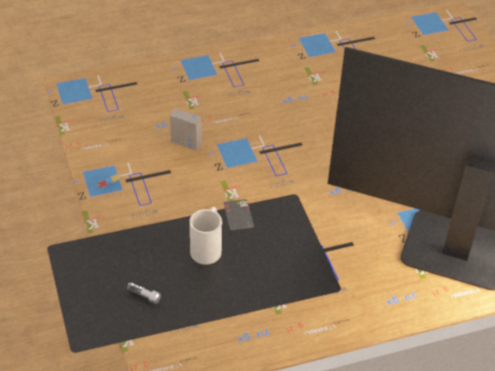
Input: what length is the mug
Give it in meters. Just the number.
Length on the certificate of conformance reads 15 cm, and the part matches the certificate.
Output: 0.15
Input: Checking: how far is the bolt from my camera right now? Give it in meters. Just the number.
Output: 2.7
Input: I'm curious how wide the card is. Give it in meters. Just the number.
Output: 0.07
